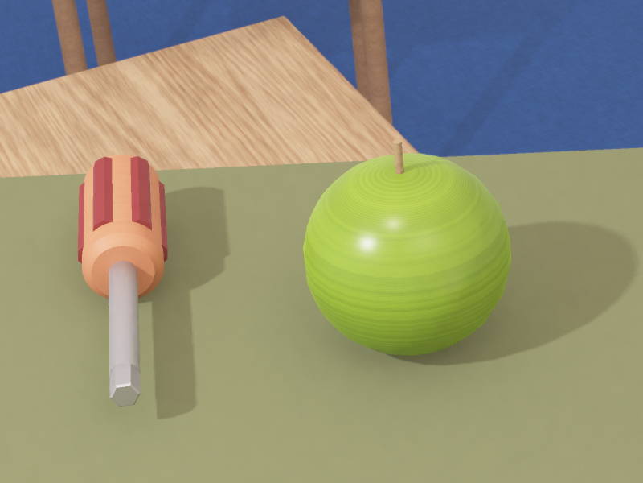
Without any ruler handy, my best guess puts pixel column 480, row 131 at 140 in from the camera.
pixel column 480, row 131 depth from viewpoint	112 in
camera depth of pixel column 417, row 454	21 in
